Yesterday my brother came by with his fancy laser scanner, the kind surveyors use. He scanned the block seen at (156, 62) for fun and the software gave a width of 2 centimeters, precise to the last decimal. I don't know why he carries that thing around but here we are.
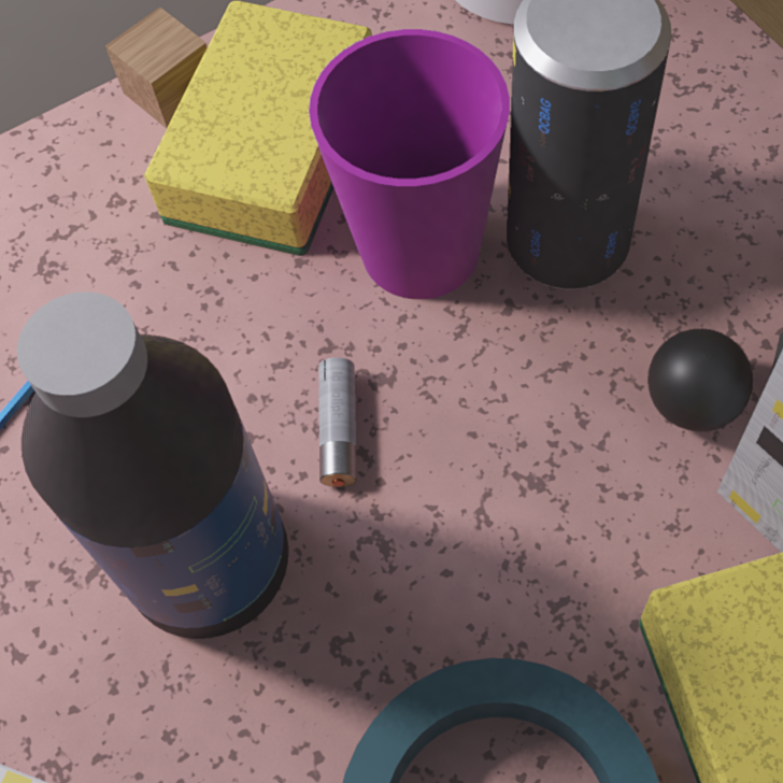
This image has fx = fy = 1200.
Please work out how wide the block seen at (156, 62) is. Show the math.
Physical size = 2.0 cm, as given
So the width is 2.0 cm.
